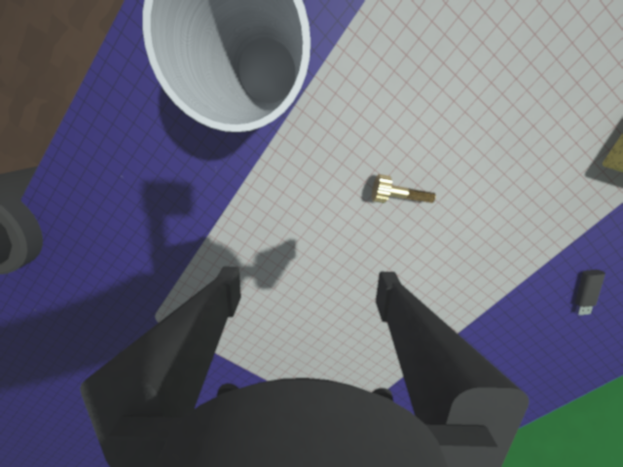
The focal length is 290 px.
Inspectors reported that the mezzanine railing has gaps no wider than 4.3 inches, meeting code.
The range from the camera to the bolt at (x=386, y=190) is 9.3 inches.
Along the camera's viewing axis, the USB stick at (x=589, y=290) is 11.3 inches out.
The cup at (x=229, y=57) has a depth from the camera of 7.9 inches.
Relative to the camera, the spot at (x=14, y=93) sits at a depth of 33.6 inches.
